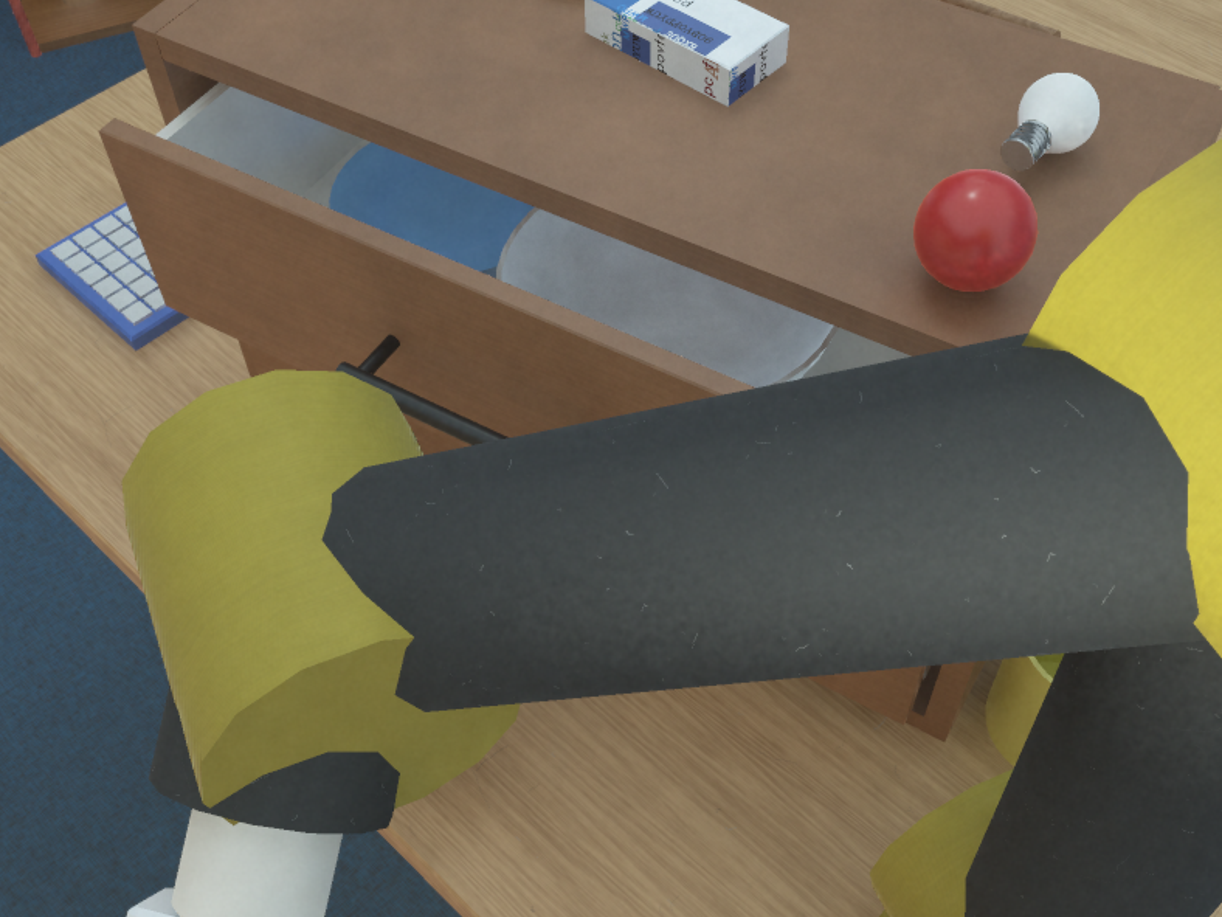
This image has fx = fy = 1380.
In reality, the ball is 4.9 cm wide.
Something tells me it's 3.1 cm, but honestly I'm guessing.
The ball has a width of 4.9 cm.
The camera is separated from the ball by 55.6 cm.
